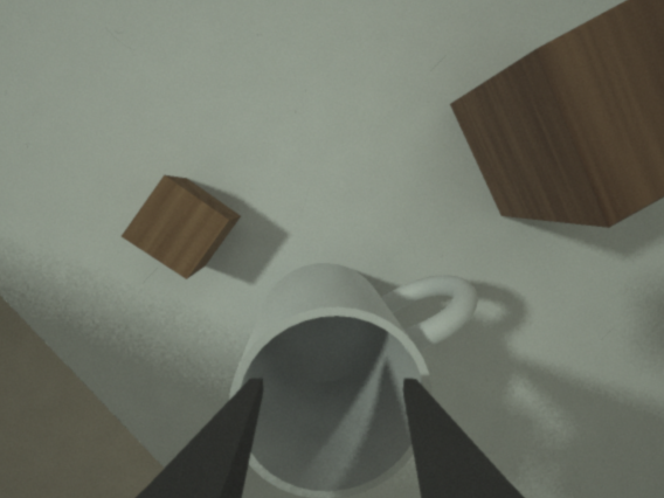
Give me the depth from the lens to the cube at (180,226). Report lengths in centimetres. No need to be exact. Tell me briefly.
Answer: Estimated at 18cm.
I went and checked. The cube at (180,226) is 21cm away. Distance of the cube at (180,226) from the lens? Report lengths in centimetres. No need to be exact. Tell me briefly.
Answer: It's 21cm.
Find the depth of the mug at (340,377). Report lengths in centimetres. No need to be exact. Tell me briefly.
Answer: It's 26cm away.
